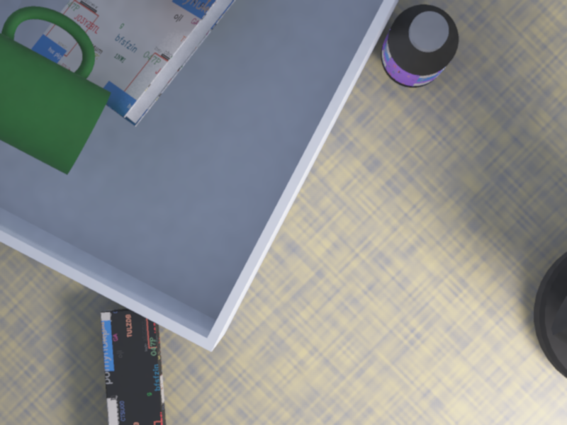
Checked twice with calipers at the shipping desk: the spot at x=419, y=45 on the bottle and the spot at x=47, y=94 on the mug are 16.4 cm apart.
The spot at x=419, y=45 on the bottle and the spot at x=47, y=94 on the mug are 16.4 cm apart.
